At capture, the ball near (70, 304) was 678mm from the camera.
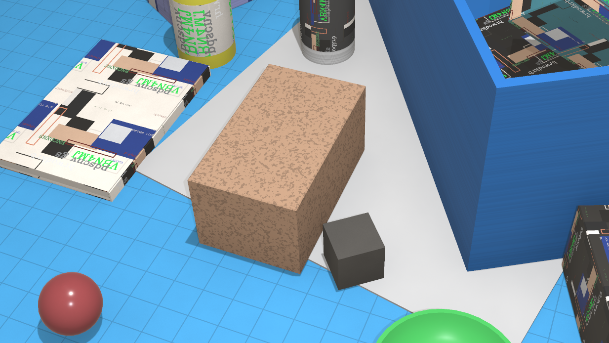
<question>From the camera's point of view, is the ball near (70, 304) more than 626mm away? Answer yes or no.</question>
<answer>yes</answer>
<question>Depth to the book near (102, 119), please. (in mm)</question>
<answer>approx. 886mm</answer>
